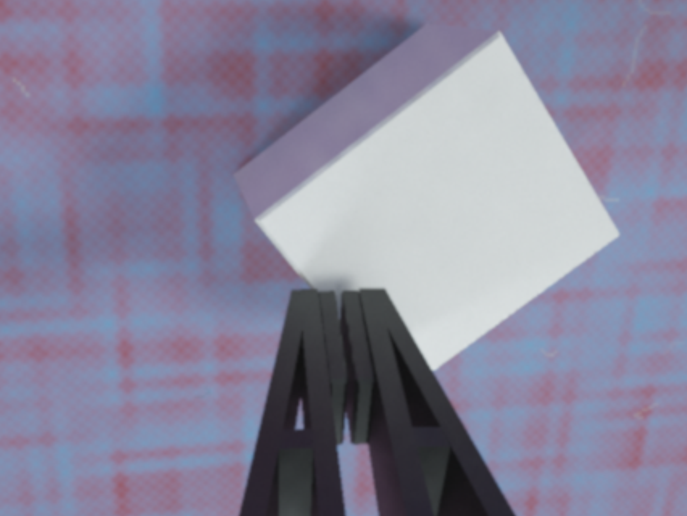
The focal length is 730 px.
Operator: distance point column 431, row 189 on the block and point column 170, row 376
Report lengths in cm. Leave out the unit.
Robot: 6
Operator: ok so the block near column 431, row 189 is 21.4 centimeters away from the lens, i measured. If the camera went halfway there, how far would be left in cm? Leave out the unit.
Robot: 10.7
